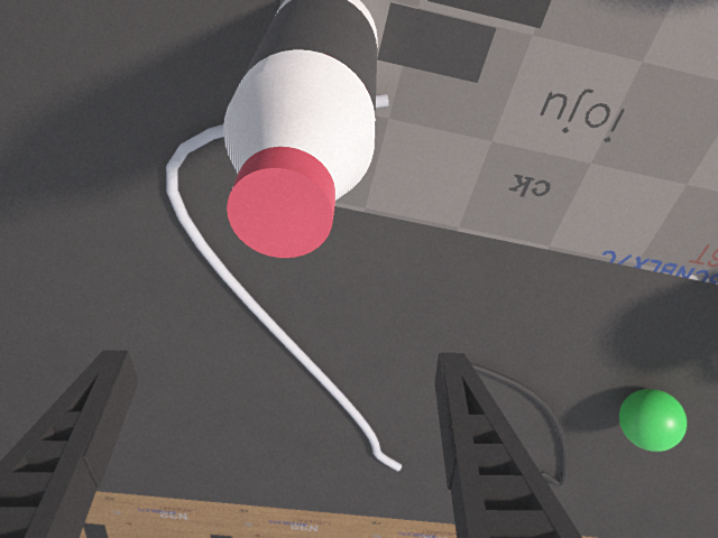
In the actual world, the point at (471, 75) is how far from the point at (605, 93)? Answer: 7 cm
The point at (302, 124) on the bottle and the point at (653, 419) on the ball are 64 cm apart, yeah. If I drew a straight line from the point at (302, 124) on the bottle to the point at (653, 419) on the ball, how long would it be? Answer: 64 cm
